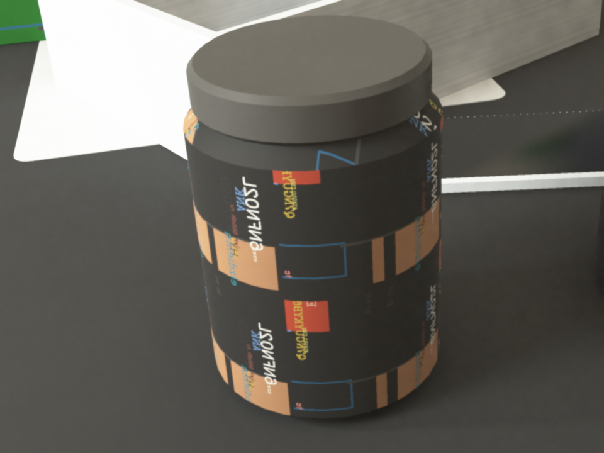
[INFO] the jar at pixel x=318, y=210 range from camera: 0.26 meters
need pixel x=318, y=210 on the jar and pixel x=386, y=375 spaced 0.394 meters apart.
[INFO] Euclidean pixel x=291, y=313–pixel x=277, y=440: 0.049 meters
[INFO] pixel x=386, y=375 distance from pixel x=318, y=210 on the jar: 0.068 meters
